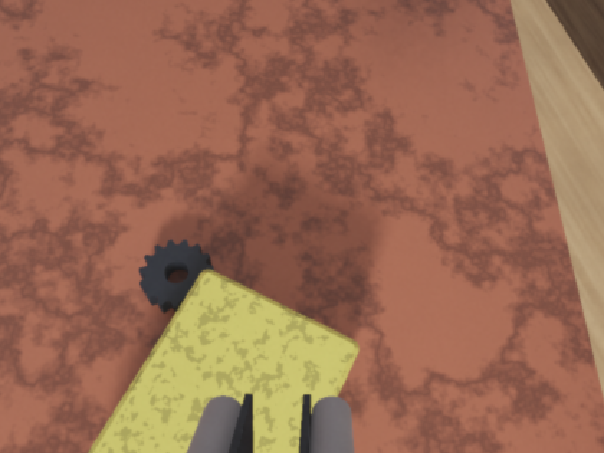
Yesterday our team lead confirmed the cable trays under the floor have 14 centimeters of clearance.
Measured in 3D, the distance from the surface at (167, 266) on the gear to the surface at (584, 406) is 18 centimeters.
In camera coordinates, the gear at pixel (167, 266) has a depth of 25 centimeters.
